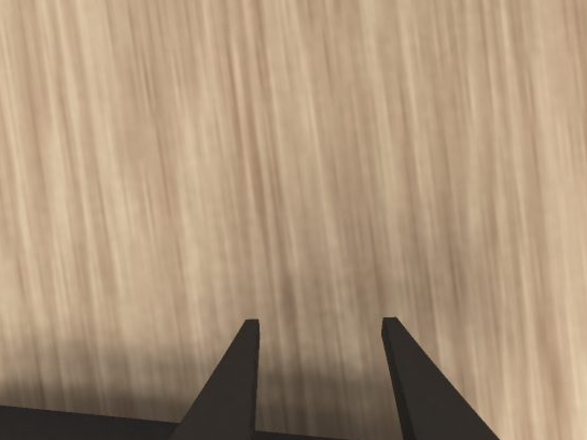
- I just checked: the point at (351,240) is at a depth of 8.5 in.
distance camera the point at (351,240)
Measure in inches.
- That's given as 8.5 in.
